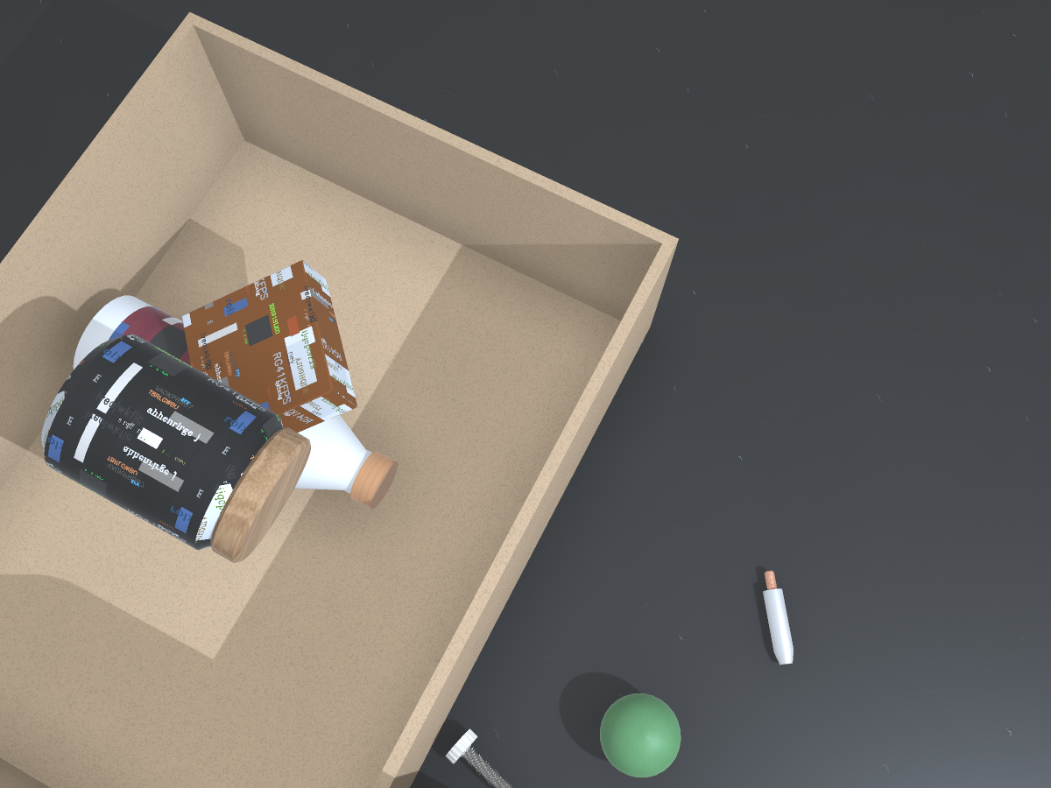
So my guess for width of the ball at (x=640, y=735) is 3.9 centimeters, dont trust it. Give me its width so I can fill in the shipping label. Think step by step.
Depth ≈ 54.6 cm
Opposite edges: (600, 735), (680, 735)
Size in pixels = 680 - 600 = 80 px
Focal length ≈ 1050 px
True size = depth * size in pixels / focal length = 54.6 * 80 / 1050 = 4.2 cm
